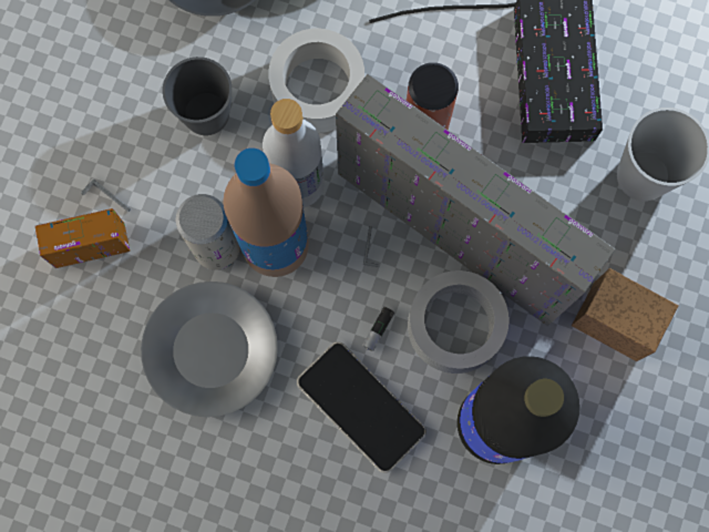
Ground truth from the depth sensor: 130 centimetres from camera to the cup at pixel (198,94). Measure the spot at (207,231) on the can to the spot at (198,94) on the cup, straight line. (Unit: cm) Straight line: 24.2 centimetres.
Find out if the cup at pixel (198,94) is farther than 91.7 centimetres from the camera yes
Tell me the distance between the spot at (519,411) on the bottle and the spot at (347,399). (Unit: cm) 31.5 centimetres
